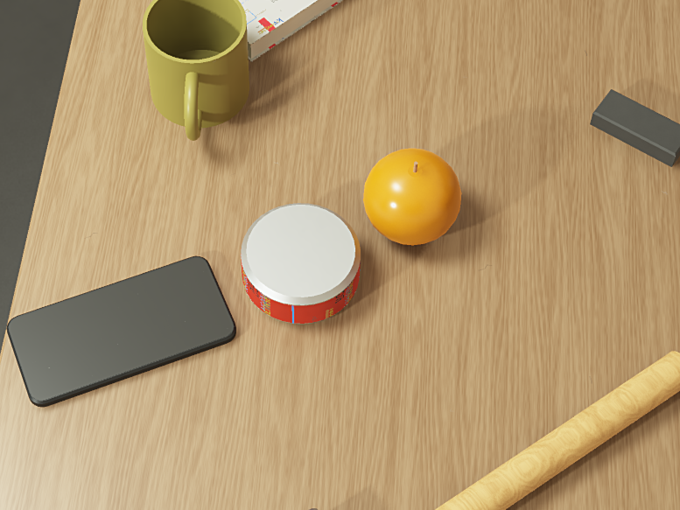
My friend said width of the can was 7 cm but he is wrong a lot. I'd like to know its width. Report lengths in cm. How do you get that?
Depth ≈ 108.5 cm
Edges: (241, 263), (360, 263)
Size in pixels = 360 - 241 = 119 px
Focal length ≈ 1540 px
Physical size = depth · size in pixels / focal length = 108.5 · 119 / 1540 = 8.4 cm
